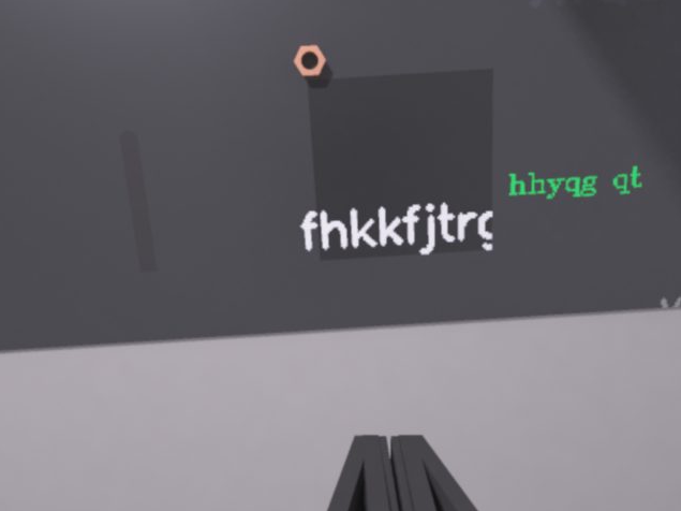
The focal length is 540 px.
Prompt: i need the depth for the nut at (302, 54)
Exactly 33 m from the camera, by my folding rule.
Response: That 33 m doesn't fit this picture. I'd estimate 0.187 m.

